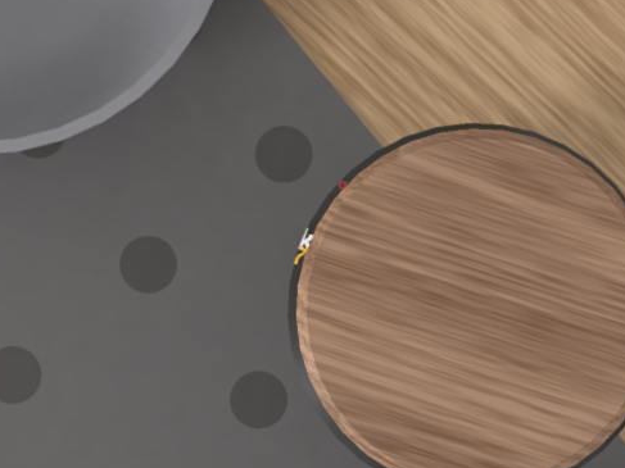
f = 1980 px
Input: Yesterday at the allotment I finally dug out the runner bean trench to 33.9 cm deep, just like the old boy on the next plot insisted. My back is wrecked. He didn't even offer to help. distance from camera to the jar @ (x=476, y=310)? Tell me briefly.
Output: 36 cm or so.
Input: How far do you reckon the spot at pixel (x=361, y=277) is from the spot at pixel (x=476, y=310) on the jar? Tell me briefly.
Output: 2.2 cm
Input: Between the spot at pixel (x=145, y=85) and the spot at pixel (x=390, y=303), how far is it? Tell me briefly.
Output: It's about 12.4 cm.
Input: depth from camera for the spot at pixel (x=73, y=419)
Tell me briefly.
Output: It's roughly 49.5 cm from the lens.
